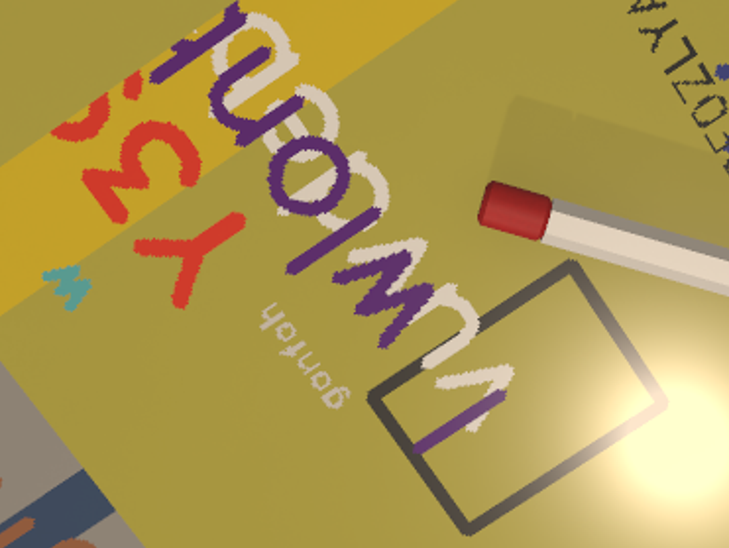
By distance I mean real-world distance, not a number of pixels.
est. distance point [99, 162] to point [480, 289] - 8.2 cm
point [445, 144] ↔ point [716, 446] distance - 8.7 cm
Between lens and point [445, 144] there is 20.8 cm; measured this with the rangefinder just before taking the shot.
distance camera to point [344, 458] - 21.9 cm
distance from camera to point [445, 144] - 20.8 cm
